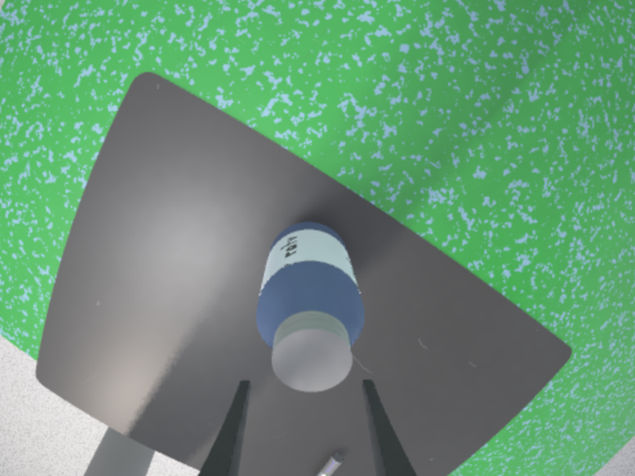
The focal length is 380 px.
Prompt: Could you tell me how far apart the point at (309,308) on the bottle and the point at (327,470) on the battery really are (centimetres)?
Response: 22.6 centimeters.

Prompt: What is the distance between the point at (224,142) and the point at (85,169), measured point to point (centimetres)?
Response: 9.5 centimeters.

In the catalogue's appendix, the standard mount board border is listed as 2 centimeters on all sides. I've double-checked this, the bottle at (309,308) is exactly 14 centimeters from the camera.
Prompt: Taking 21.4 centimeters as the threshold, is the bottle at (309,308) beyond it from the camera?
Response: No.

